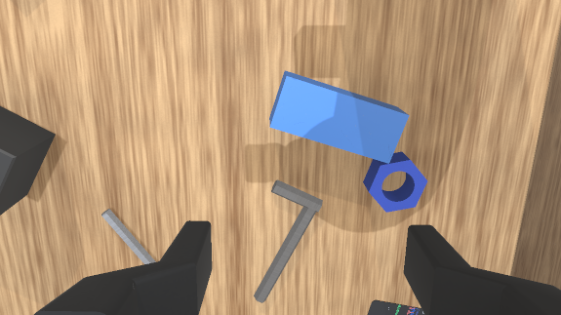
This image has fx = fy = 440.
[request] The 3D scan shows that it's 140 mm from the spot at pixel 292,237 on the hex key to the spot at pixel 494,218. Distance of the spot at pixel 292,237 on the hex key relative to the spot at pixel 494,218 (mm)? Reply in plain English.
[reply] I get 140 millimetres.
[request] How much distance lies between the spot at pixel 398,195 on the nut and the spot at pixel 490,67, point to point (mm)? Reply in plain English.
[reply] It comes to 97 millimetres.
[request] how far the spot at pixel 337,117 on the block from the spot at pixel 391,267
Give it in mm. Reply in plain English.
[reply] 127 millimetres
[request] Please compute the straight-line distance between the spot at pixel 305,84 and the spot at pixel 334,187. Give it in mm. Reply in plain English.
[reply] I get 80 millimetres.
